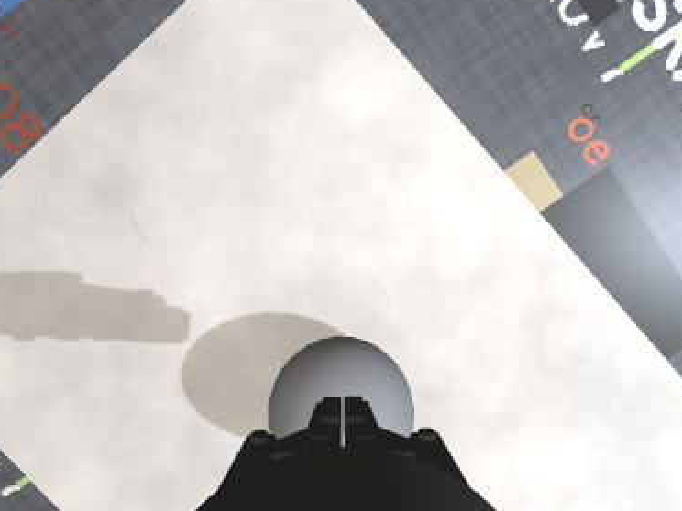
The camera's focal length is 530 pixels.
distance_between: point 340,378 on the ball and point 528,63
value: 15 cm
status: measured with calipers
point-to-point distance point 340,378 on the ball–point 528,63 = 15 cm
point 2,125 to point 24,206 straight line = 4 cm
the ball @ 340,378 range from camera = 19 cm
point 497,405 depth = 24 cm
